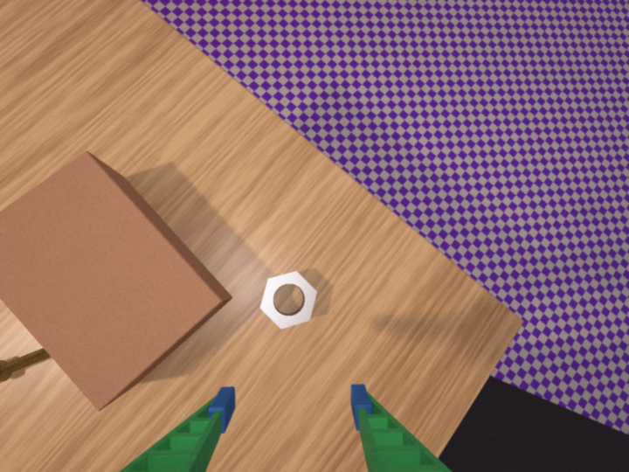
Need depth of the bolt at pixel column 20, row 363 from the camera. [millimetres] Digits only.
220
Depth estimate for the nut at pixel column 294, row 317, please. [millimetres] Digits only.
238
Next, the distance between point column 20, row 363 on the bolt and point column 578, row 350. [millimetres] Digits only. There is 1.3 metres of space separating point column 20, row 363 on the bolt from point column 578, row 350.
1300
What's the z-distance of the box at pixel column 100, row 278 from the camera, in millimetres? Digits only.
196
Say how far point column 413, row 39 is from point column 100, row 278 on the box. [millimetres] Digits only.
1212
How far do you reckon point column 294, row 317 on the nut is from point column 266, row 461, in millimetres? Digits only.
111
